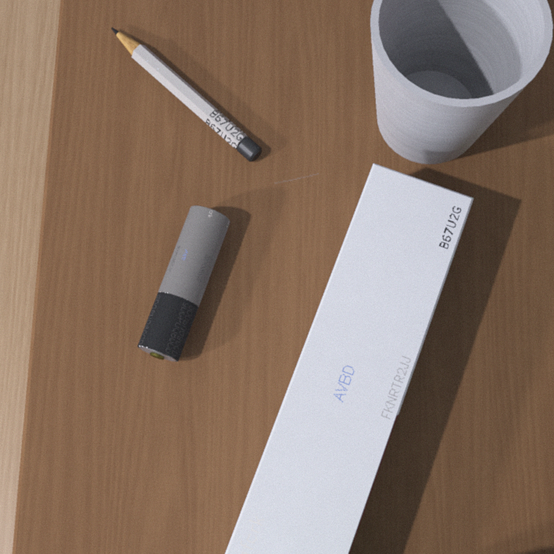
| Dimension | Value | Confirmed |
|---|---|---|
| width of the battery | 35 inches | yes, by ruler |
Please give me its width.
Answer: About 0.7 inches, going by the photo. Is 35 inches a typo?
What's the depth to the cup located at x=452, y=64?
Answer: around 16.4 inches
